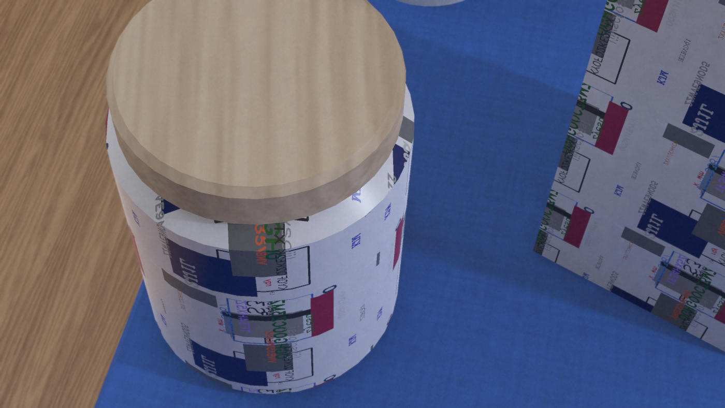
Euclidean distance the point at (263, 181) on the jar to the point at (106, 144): 5.1 cm
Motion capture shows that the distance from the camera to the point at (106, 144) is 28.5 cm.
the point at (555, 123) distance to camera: 40.5 cm
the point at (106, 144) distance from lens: 28.5 cm
